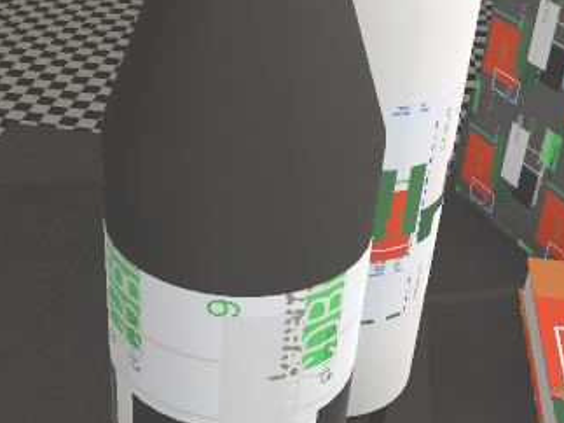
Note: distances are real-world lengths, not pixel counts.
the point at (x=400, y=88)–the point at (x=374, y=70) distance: 9 mm
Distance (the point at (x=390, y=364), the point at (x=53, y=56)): 2074 mm
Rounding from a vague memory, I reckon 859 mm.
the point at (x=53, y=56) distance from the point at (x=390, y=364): 2074 mm
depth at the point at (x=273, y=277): 183 mm
